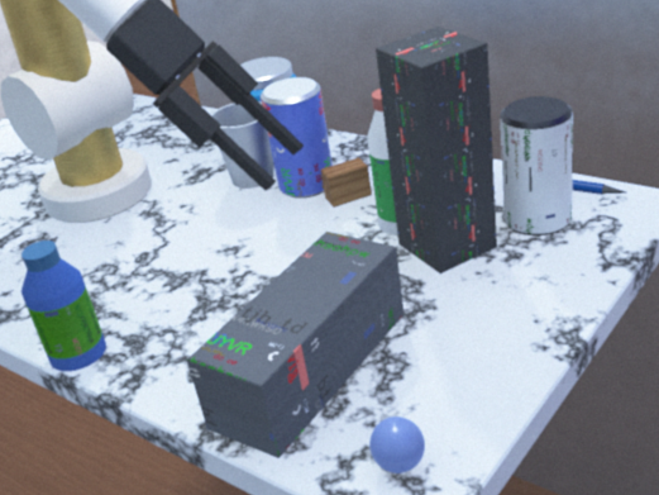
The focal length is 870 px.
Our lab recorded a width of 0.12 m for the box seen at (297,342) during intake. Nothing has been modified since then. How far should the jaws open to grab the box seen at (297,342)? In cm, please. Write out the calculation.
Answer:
Real span ≈ 12.0 cm (as stated)
There's nothing to calculate: the width is 12.0 cm.
